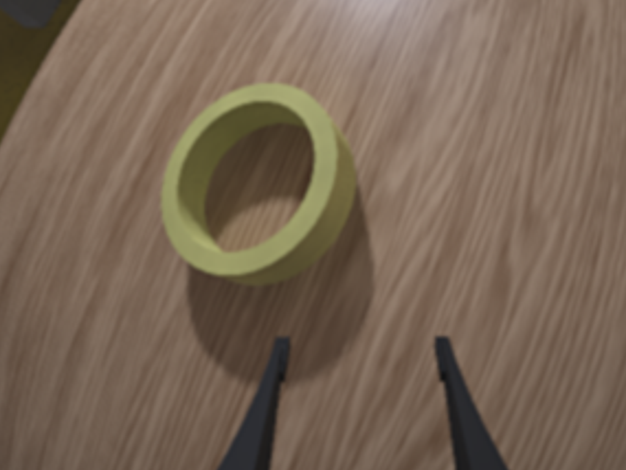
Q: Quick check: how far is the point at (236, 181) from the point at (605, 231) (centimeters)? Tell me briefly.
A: That's roughly 18 cm.
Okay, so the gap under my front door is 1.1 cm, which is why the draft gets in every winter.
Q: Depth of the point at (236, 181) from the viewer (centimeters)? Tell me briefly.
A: 25 cm.
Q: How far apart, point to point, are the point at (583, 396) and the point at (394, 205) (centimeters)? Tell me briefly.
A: That's roughly 11.4 cm.
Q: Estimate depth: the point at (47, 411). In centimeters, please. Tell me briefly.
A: The depth is 26.8 cm.
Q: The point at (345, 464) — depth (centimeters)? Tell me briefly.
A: Approximately 18.7 cm.
